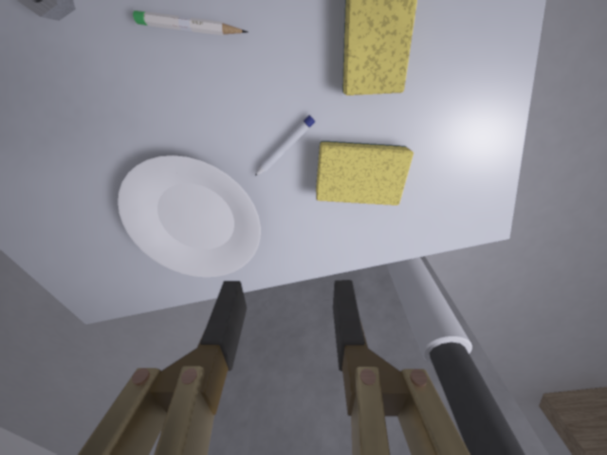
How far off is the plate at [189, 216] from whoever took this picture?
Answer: 35.1cm
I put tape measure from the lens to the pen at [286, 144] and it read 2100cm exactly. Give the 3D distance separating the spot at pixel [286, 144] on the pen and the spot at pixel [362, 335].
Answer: 24.5cm
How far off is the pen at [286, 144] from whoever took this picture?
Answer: 2100cm can't be right. It looks like about 28.9cm.
